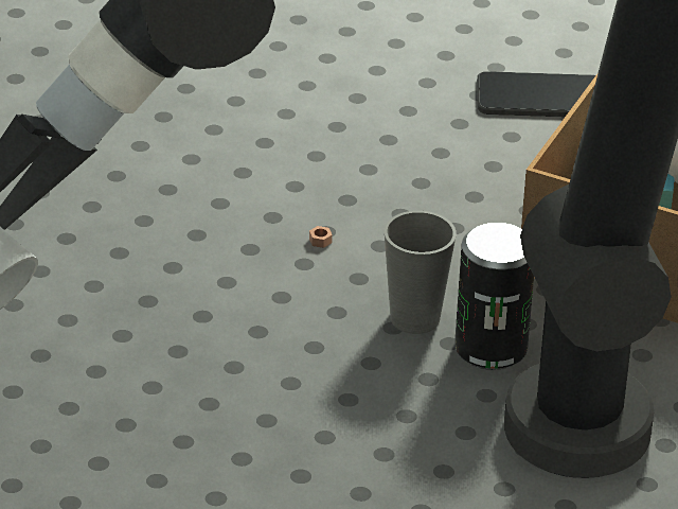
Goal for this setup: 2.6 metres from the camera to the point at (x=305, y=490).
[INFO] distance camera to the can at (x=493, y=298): 2.6 metres.
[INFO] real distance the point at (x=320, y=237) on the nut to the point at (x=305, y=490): 0.3 metres.
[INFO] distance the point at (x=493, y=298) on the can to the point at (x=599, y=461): 0.2 metres.
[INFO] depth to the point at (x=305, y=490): 2.5 metres.
